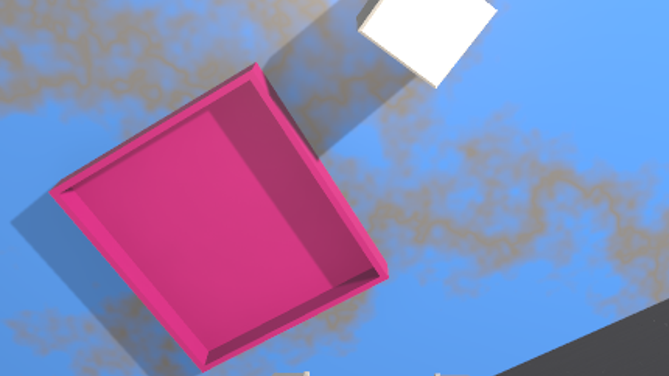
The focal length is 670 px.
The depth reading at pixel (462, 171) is 36 cm.
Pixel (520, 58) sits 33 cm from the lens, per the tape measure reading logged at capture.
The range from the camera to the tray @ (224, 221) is 36 cm.
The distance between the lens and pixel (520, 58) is 33 cm.
